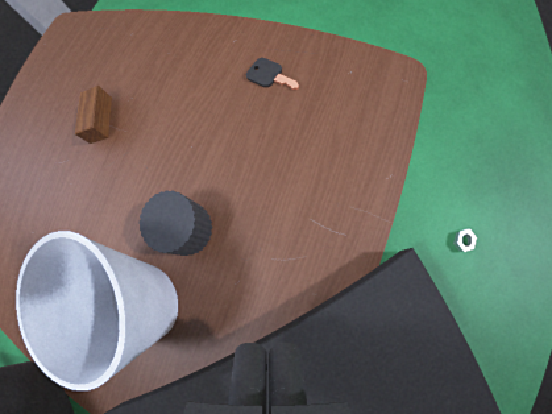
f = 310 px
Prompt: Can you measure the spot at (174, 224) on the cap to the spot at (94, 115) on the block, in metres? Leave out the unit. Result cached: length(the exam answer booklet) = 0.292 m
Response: 0.122

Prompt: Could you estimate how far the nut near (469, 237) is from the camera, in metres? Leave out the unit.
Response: 0.173

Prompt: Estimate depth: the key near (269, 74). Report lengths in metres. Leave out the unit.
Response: 0.211

